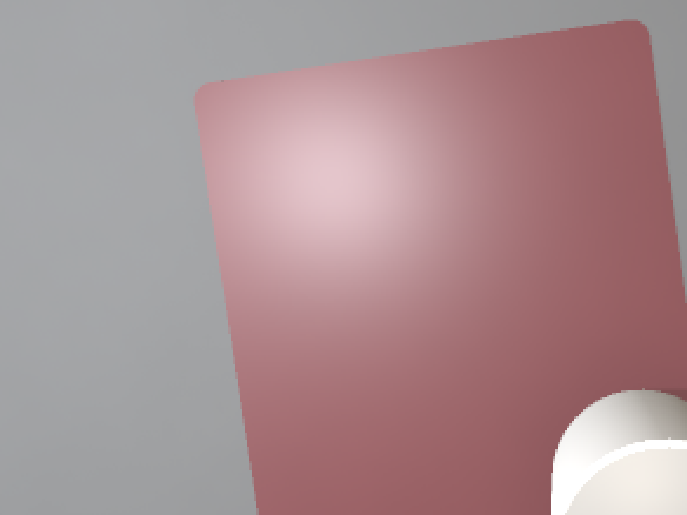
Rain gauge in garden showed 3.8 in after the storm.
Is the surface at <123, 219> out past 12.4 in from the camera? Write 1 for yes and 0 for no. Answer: 1
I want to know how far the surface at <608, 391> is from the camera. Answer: approximately 14.3 in
